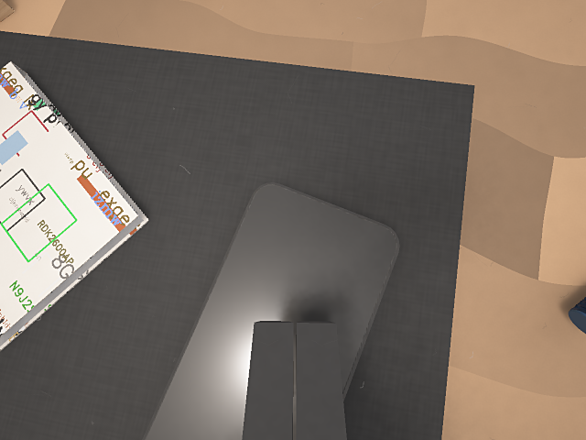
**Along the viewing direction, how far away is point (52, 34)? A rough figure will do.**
21cm.

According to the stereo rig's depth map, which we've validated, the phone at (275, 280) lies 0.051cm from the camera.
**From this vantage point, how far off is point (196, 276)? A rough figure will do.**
18cm.

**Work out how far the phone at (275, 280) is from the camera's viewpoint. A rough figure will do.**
That 0.051cm doesn't fit this picture. I'd estimate 16cm.

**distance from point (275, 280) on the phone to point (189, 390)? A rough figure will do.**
6cm.

